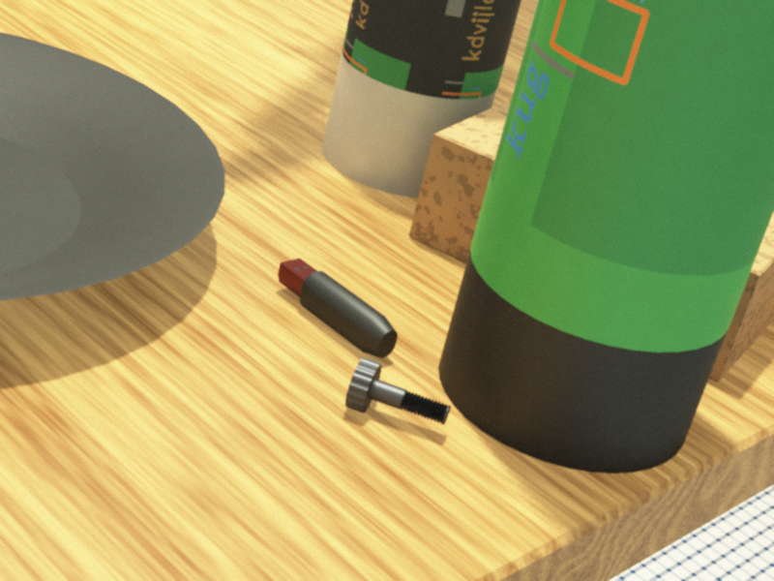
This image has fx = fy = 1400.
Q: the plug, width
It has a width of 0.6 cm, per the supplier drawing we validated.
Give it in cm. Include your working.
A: True size ≈ 0.6 cm (given)
There's nothing to calculate: the width is 0.6 cm.
